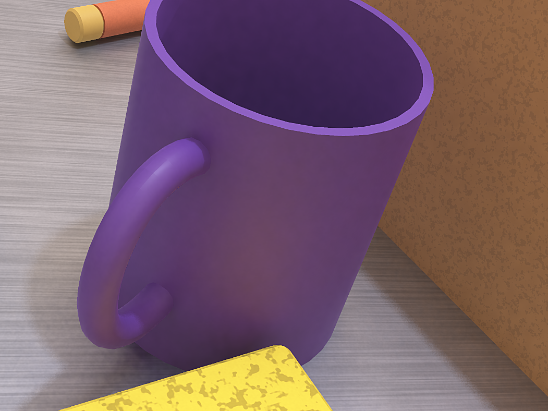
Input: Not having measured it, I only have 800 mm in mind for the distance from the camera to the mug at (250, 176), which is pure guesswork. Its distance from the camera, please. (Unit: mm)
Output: 247
